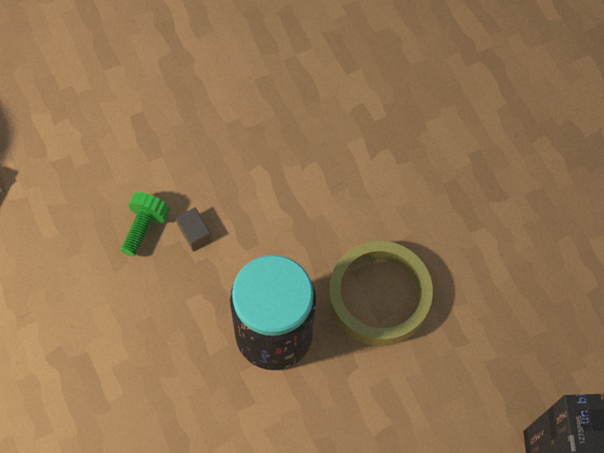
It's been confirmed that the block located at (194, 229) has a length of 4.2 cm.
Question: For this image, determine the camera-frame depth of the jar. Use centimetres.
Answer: The jar sits 98.6 cm from the camera.

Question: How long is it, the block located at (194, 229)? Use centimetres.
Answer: Along its longest axis, the block located at (194, 229) measures 4.2 cm.

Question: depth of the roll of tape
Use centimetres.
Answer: In camera coordinates, the roll of tape has a depth of 114.5 cm.

